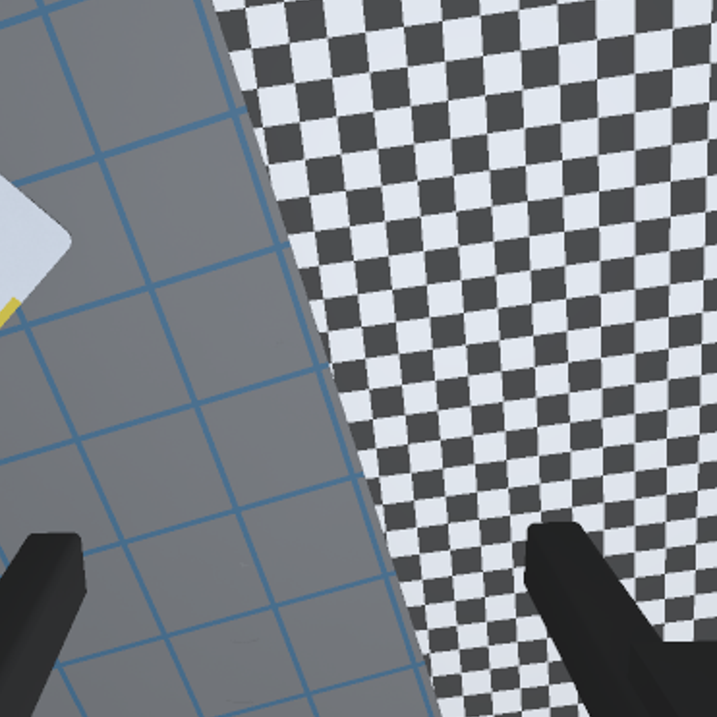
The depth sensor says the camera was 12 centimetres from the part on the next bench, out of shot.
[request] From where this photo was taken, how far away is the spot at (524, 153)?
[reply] Approximately 18.3 centimetres
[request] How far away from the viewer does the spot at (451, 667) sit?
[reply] Approximately 23.6 centimetres
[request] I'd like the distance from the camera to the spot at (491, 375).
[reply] Approximately 20.3 centimetres
